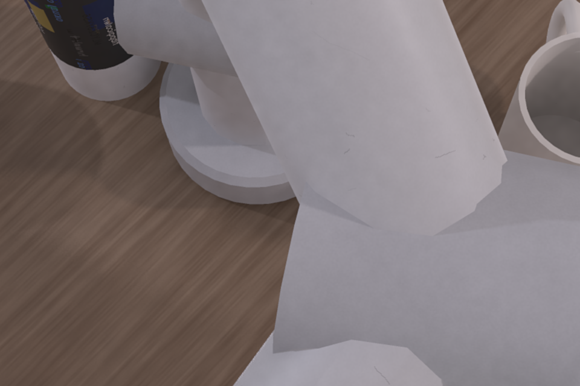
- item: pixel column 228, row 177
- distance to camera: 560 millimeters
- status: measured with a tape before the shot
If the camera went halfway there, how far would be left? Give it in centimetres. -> 28 cm
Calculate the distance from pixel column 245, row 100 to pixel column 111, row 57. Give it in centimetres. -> approximately 9.5 cm
